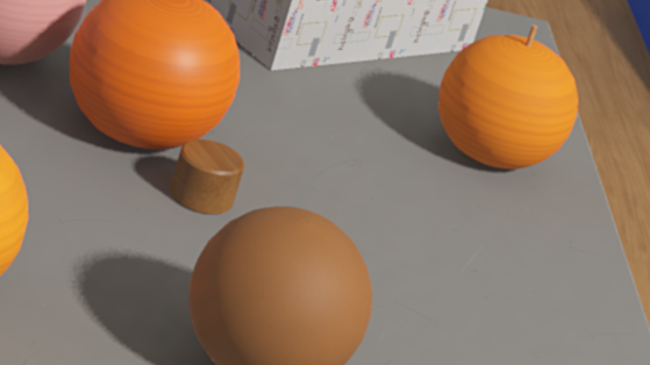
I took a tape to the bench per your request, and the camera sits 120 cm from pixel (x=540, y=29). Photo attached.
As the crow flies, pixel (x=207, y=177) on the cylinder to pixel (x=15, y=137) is 8.7 cm.
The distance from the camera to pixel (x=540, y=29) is 120 cm.
